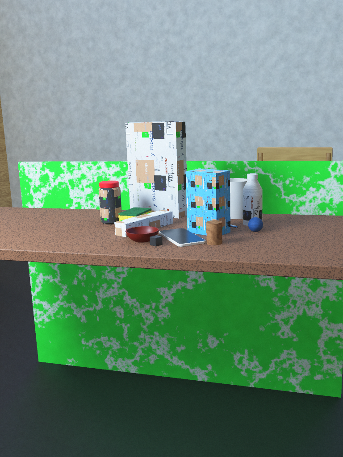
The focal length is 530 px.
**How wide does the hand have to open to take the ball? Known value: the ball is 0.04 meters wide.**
0.04 meters

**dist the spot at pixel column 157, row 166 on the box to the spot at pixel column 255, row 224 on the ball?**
~0.41 meters

